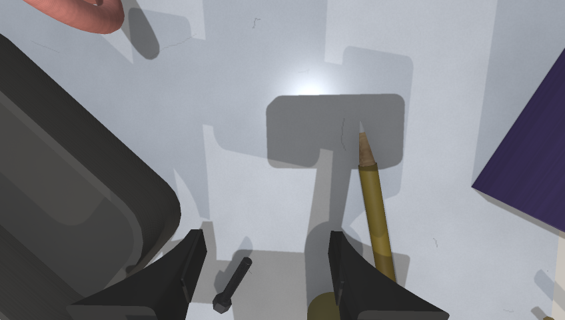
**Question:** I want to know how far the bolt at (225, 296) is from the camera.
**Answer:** 151 millimetres.

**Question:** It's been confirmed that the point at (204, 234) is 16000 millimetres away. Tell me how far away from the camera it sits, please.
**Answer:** About 154 millimetres, going by the photo. Is 16000 millimetres a typo?

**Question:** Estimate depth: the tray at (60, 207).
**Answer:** 160 millimetres.

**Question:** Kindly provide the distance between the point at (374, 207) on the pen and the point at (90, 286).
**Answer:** 182 millimetres.

